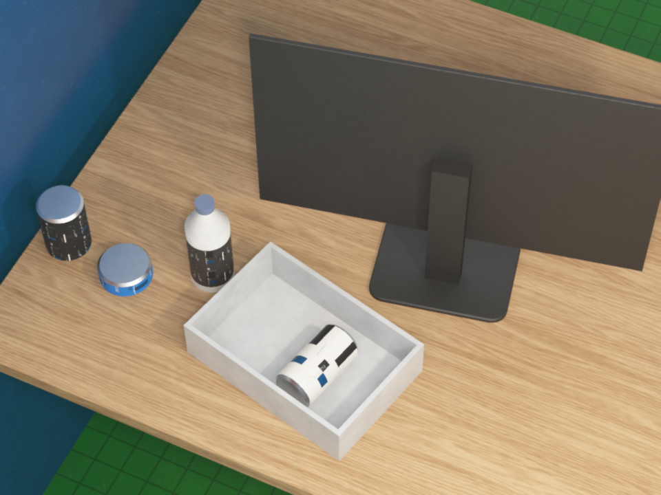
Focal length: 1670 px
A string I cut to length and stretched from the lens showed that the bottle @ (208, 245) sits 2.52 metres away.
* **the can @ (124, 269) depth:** 2.61 metres
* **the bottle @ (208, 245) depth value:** 2.52 metres
